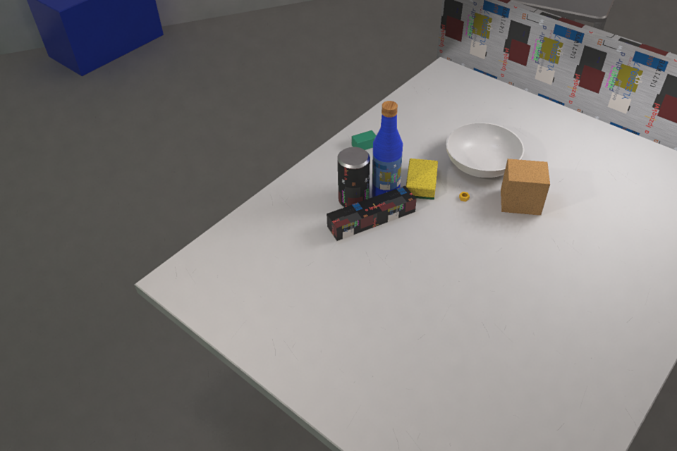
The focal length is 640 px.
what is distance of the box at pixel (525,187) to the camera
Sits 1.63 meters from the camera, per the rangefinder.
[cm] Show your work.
Distance ≈ 163.0 cm (given)
No estimate is needed, so the answer is 163.0 cm.
